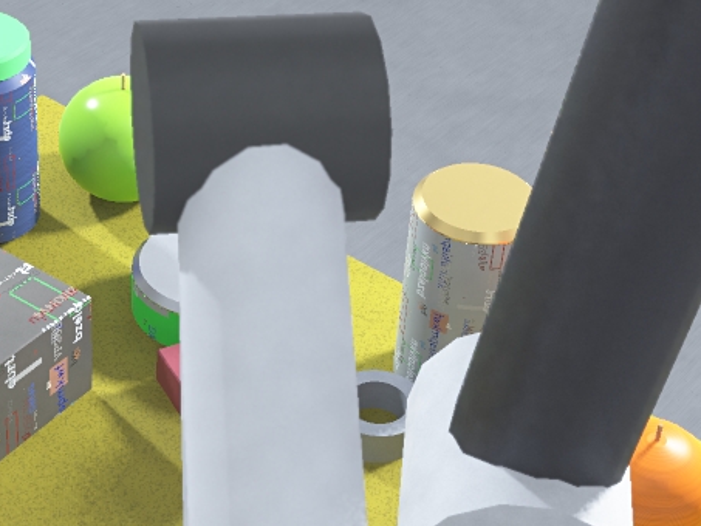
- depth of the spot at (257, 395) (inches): 17
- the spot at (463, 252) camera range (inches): 36
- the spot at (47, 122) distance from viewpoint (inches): 46
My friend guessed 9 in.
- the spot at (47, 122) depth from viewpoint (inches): 46
